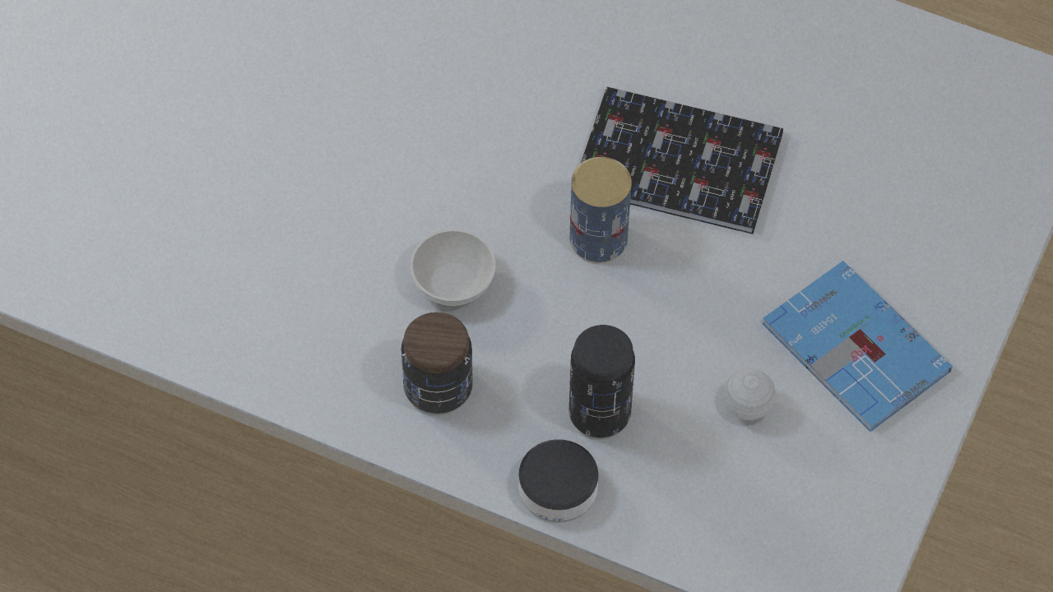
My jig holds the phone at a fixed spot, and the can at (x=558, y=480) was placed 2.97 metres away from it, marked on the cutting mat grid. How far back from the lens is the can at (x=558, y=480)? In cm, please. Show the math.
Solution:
Depth = 297.0 cm (as stated)
So the depth is 297.0 cm.
